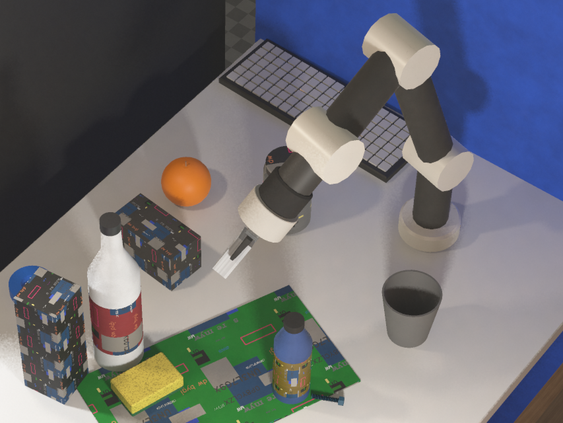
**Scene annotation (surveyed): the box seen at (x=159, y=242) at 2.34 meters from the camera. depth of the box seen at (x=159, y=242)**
Relative to the camera, the box seen at (x=159, y=242) sits at a depth of 2.34 meters.

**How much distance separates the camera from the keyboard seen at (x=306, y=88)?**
The z-distance from the camera to the keyboard seen at (x=306, y=88) is 2.59 meters.

